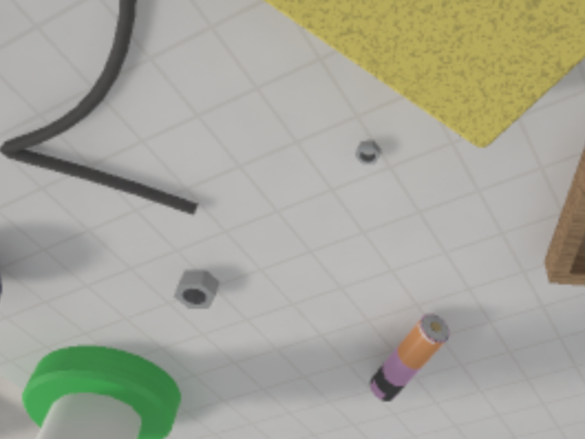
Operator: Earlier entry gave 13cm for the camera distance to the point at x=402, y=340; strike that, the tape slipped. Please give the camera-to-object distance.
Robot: 36.1cm or so.
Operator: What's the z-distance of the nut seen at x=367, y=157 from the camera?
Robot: The depth is 28.3cm.
